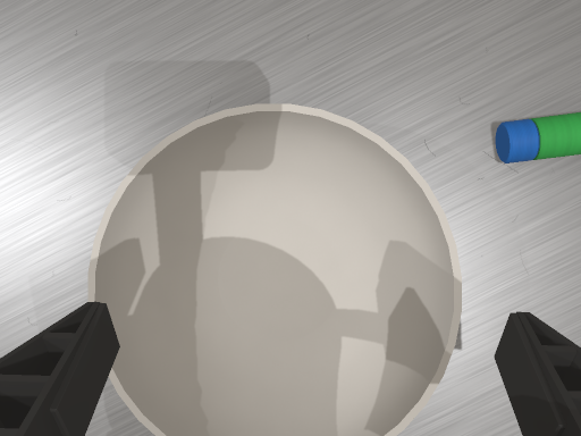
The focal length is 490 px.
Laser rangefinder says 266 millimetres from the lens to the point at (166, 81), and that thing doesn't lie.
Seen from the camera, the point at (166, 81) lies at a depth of 266 millimetres.
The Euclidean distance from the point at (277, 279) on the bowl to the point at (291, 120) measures 84 millimetres.
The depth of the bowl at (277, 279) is 257 millimetres.
